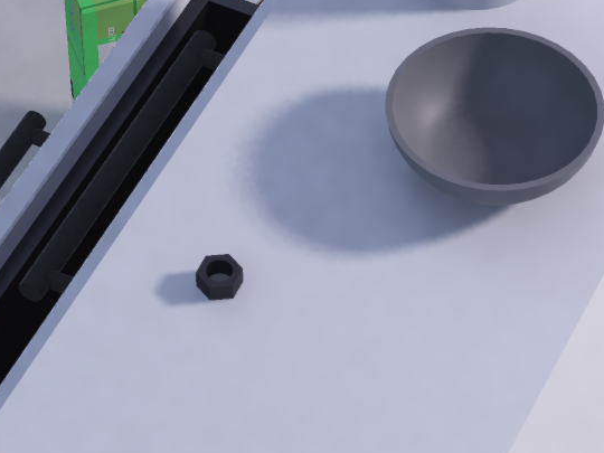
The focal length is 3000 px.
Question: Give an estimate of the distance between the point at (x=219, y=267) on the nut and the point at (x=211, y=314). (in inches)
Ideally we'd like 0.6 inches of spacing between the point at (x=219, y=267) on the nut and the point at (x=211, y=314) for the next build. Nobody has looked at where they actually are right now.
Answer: Approx. 0.8 inches

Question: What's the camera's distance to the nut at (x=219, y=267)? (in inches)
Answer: Approx. 46.4 inches

